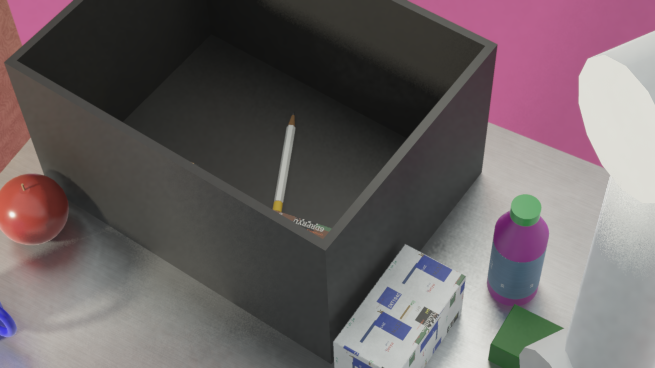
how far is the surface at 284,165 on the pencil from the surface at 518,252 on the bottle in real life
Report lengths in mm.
317
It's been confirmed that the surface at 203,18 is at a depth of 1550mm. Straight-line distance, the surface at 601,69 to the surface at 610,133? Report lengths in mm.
44
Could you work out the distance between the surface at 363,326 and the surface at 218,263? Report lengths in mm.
169
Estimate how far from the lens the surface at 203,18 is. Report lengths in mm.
1550
